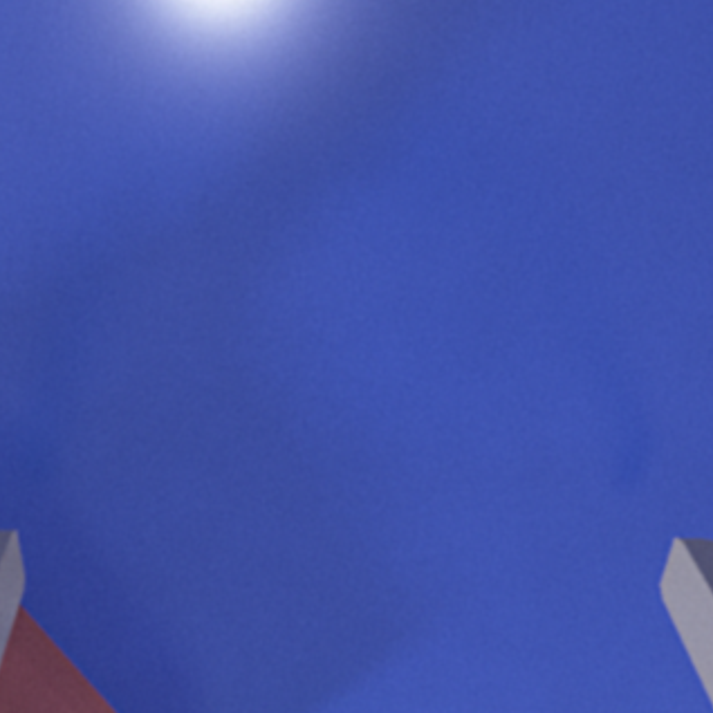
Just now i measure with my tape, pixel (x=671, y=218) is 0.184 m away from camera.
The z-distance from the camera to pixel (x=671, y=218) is 0.184 m.
